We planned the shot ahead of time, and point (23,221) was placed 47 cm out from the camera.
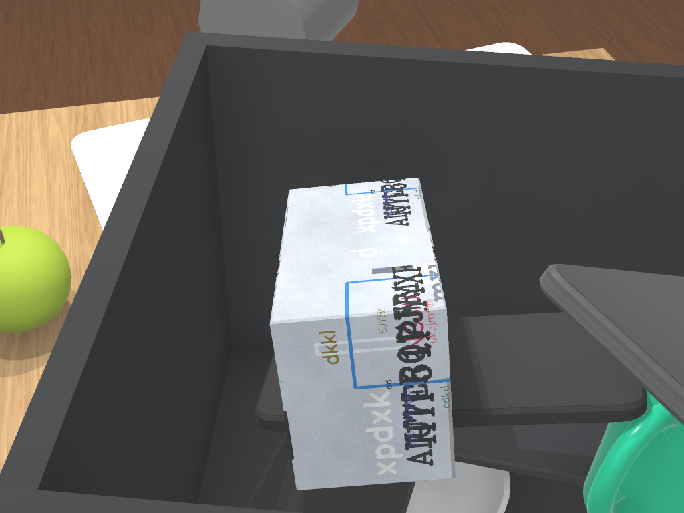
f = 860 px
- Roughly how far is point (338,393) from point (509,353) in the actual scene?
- Measured in 3D, the distance from point (338,393) to point (509,353) is 7 cm.
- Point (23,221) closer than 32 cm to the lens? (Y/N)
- N
